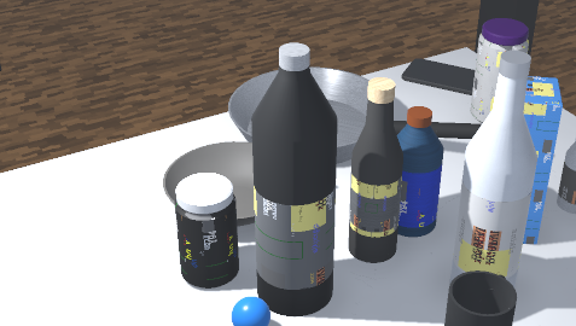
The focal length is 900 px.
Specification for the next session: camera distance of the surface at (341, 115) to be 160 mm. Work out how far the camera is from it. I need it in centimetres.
137.2 cm
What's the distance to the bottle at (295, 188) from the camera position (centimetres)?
91.4 cm
